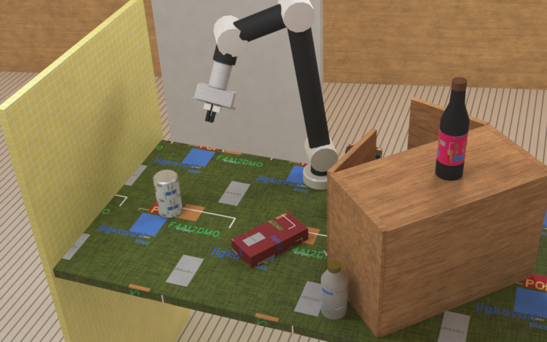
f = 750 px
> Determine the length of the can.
about 0.13 meters
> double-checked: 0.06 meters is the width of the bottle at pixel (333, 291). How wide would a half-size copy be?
0.03 meters
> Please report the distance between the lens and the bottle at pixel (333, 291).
about 1.72 meters
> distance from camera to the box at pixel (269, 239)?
about 1.96 meters
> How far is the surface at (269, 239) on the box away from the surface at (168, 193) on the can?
about 0.32 meters
